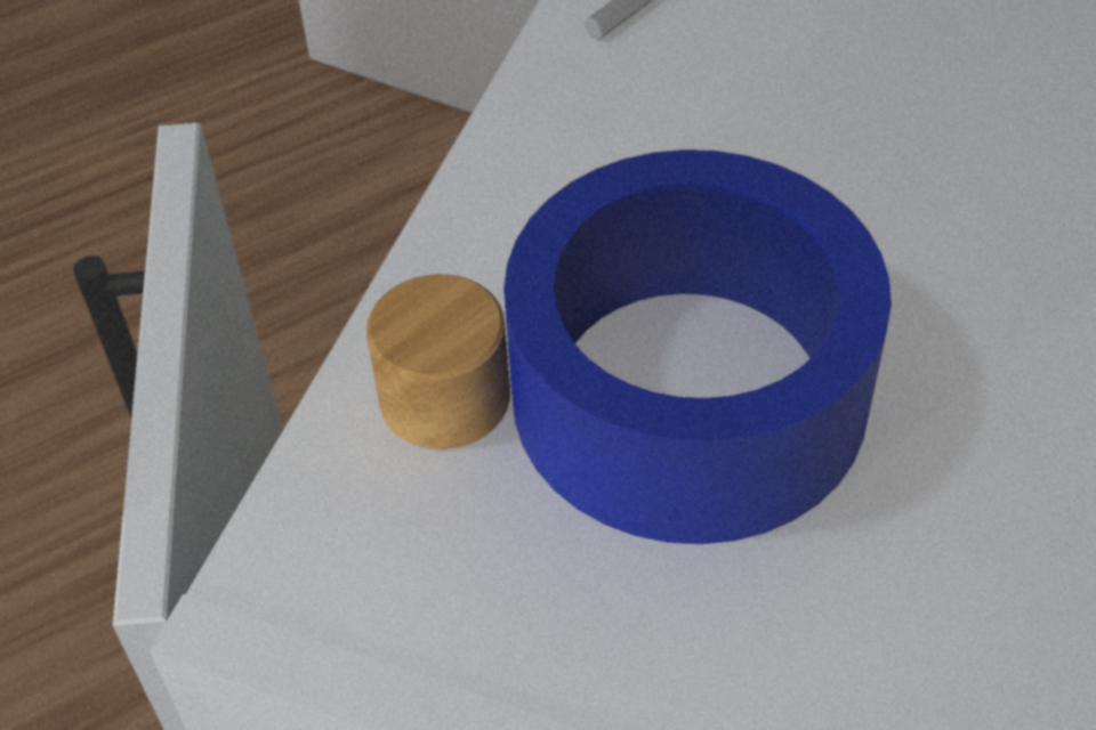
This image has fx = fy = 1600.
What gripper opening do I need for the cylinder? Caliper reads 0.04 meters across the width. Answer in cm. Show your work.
True size ≈ 4.0 cm, as given
Answer: 4.0 cm
